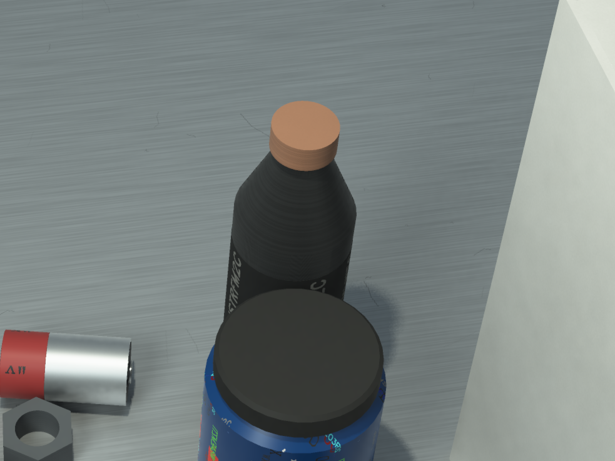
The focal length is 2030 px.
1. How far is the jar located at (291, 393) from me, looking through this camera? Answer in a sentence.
The depth is 86.9cm.
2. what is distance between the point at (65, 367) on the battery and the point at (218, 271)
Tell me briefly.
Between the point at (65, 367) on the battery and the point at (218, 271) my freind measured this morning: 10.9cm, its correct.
Using the given value, 10.9cm.
